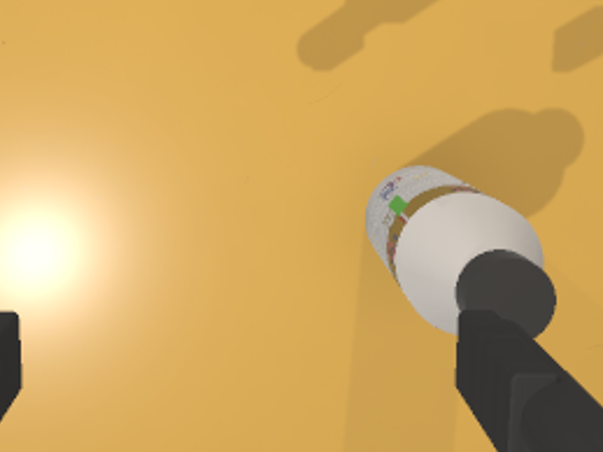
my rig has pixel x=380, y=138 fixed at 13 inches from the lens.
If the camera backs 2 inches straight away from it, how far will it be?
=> 15 inches.
